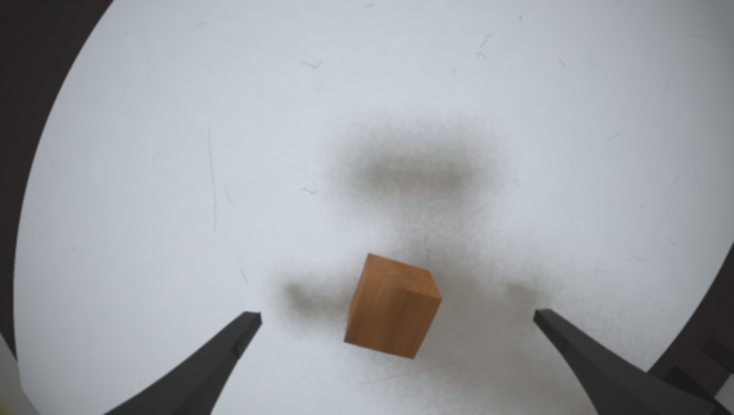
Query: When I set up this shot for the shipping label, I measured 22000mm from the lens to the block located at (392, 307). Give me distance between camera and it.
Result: That 22000mm doesn't fit this picture. I'd estimate 109mm.
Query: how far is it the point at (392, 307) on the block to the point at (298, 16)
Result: 141mm.
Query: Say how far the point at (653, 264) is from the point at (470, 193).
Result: 164mm.
